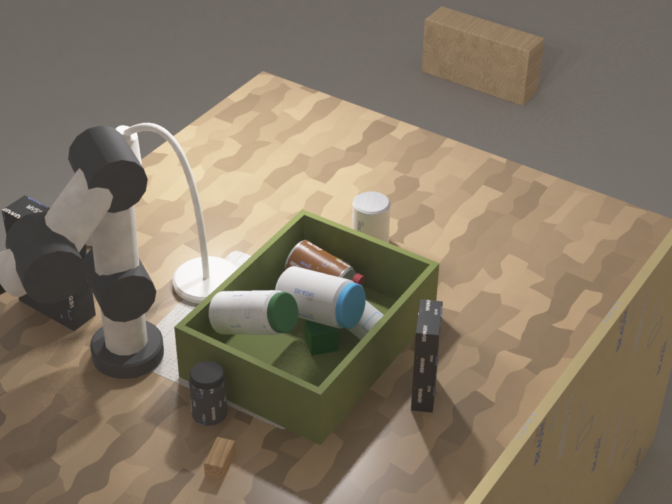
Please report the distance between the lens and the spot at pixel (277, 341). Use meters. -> 2.33
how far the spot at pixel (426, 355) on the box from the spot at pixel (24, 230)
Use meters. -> 0.68
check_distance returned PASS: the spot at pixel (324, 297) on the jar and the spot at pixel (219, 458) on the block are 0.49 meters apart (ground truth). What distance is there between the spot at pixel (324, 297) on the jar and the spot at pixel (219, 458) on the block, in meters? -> 0.49
